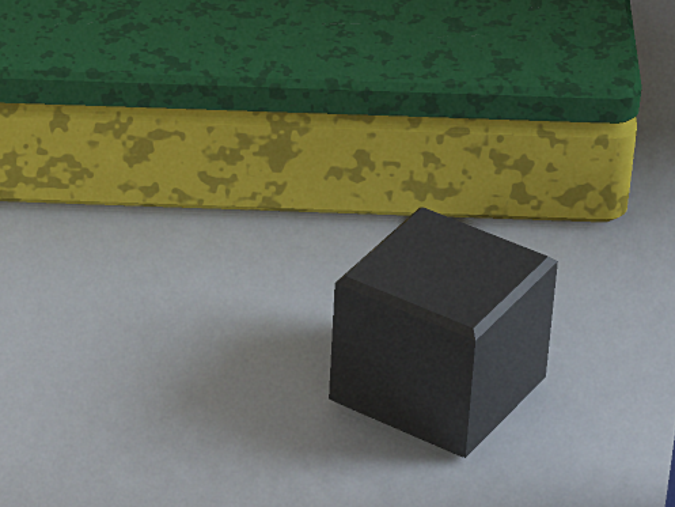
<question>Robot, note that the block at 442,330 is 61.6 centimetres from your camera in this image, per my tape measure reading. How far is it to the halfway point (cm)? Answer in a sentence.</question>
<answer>Going by the figure you gave, it's 30.8 centimetres.</answer>
